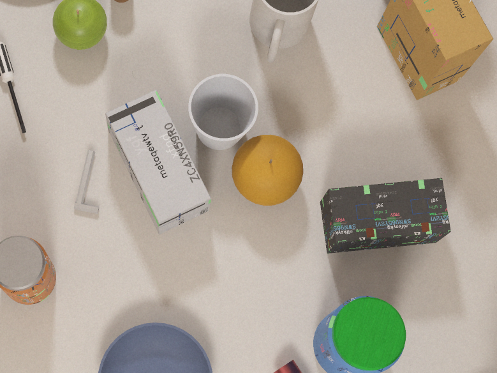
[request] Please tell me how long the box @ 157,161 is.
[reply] 0.15m
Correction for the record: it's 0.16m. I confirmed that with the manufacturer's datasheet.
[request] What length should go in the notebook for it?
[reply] 0.16m
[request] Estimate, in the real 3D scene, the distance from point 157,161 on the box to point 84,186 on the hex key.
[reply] 0.12m
